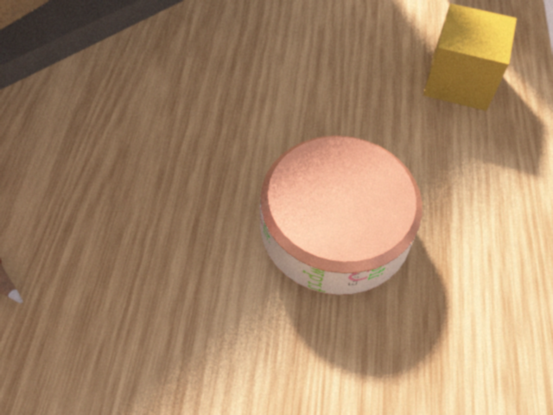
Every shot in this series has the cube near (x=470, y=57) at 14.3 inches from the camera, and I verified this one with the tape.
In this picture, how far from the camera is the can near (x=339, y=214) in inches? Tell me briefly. 12.2 inches from the camera.
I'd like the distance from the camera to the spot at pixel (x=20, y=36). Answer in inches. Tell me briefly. The depth is 15.6 inches.
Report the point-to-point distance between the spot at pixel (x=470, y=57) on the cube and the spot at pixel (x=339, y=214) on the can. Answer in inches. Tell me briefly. 5.4 inches
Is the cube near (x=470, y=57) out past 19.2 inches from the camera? No
